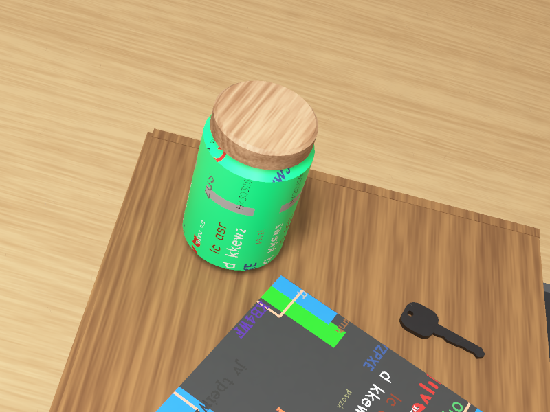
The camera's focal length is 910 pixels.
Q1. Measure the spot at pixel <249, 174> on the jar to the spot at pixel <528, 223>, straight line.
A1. 69.3 cm

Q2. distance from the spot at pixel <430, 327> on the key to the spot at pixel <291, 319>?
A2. 9.3 cm

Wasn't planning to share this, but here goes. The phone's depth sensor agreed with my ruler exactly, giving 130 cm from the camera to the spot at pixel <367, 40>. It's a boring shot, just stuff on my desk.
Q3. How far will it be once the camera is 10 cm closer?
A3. 120 cm

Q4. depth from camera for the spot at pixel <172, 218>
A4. 58.1 cm

